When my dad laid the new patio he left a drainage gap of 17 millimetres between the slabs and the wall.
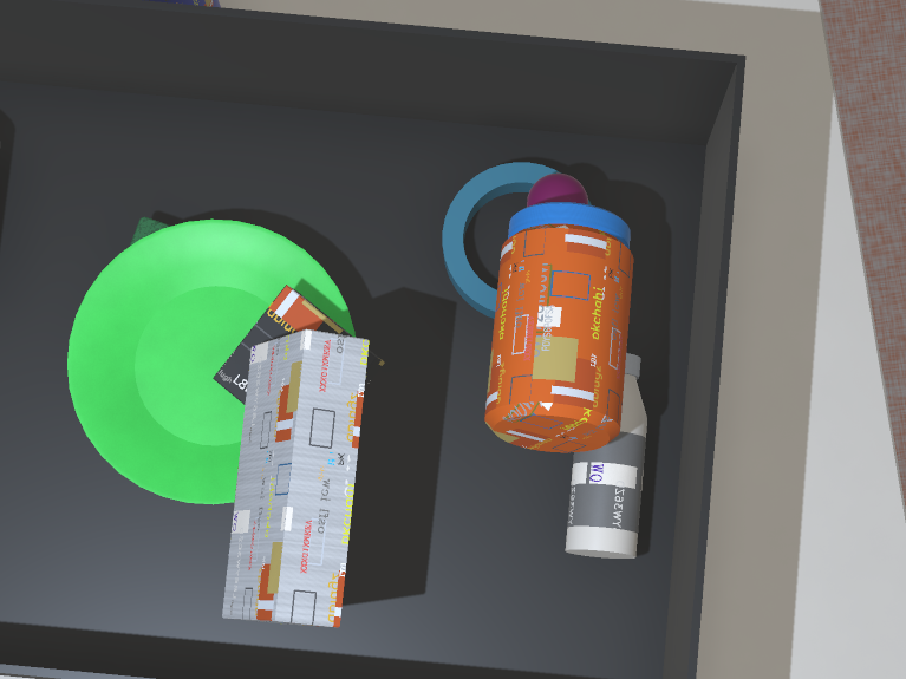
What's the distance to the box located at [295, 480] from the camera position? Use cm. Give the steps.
True size: about 16.7 cm
Edge pixels: (280, 622), (311, 330)
Size in pixels = sqrt((311 - 280)^2 + (622 - 330)^2) = 294 px
Focal length: about 2010 px
Depth = focal length * true size / size in pixels = 2010 * 16.7 / 294 = 114.2 cm
